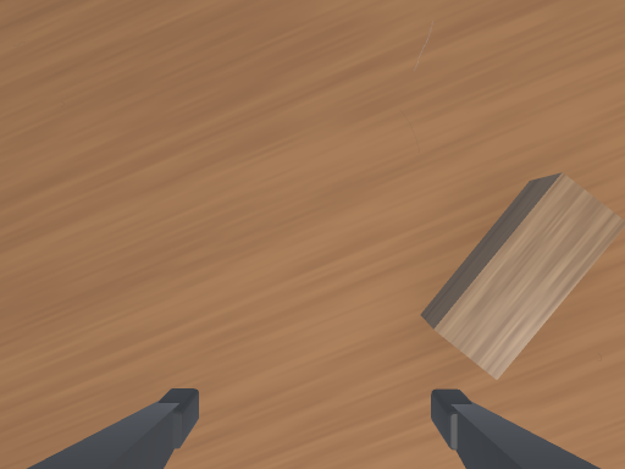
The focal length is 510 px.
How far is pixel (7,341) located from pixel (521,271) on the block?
24.9 cm
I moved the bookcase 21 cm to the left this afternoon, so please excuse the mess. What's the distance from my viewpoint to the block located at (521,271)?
20.7 cm
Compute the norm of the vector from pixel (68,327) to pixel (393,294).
16.4 cm
